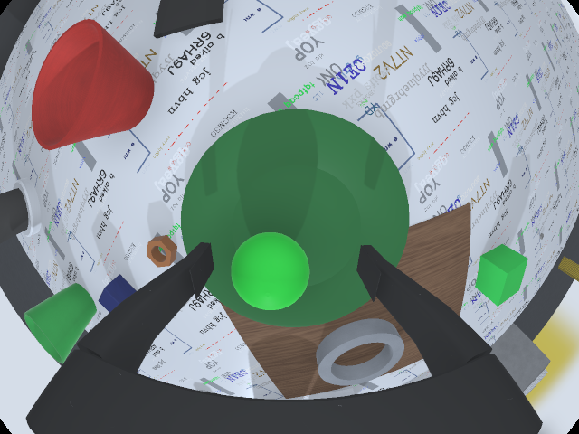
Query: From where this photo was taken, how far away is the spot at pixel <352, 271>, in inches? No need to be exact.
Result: 7in.
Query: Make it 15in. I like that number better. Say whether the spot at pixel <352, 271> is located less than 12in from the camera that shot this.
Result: Yes.
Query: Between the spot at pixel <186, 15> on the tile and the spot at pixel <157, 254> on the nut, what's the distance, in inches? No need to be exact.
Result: 9in.
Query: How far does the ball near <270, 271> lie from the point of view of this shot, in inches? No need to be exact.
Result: 5in.
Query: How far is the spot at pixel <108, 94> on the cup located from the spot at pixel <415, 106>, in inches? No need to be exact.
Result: 9in.
